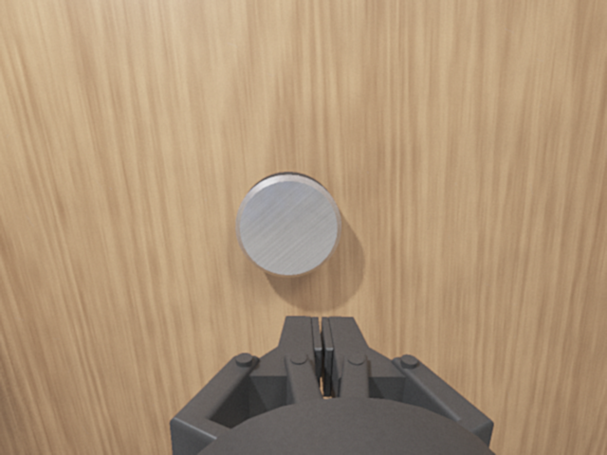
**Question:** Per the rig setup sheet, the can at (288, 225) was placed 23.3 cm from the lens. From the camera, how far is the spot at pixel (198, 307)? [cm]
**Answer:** Depth: 27.7 cm.

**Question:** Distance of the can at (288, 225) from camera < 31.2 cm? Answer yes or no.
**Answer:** yes

